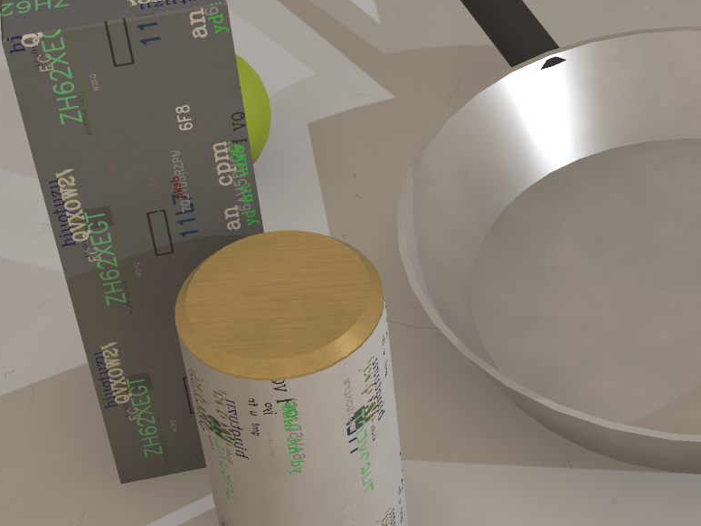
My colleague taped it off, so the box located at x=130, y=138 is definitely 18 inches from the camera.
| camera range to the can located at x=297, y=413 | 17.6 inches. |
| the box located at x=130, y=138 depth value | 18 inches. |
